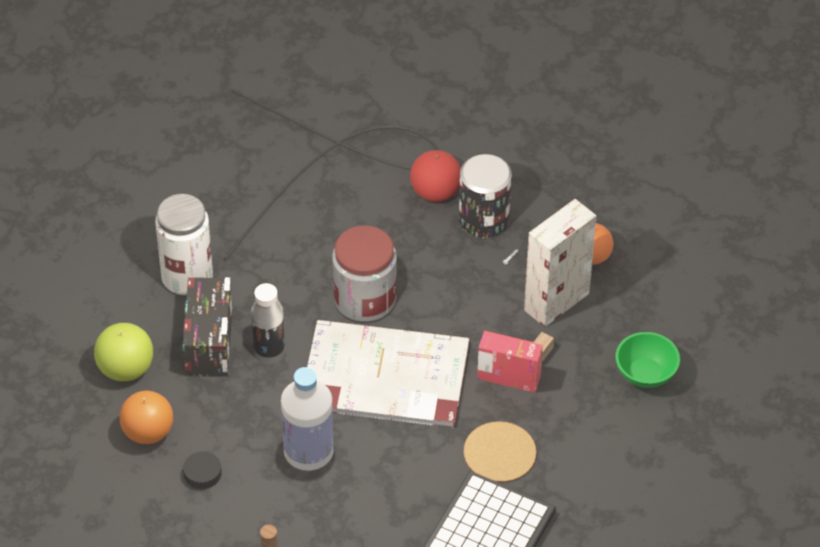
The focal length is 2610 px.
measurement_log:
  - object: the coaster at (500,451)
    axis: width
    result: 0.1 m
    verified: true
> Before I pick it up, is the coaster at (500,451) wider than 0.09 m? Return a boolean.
True
